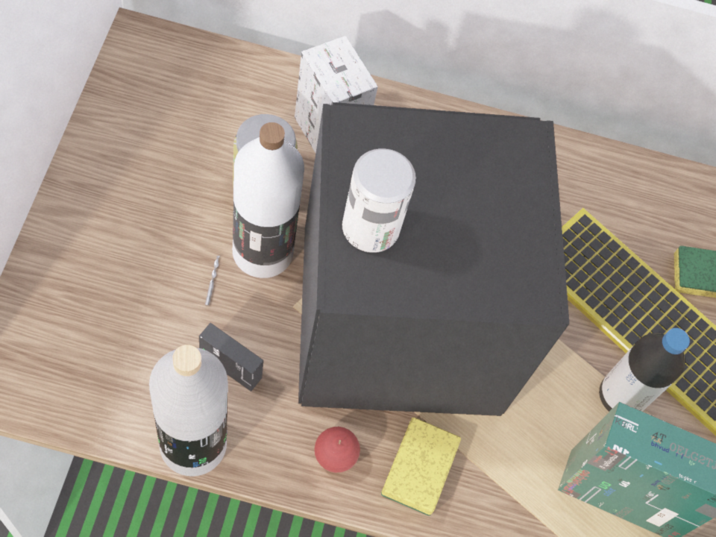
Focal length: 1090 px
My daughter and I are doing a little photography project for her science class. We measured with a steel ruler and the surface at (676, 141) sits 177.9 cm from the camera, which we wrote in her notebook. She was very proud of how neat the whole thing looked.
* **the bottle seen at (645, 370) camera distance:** 139.6 cm
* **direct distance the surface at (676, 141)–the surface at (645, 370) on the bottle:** 53.2 cm
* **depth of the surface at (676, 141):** 177.9 cm
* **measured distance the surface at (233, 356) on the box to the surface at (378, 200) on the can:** 39.8 cm
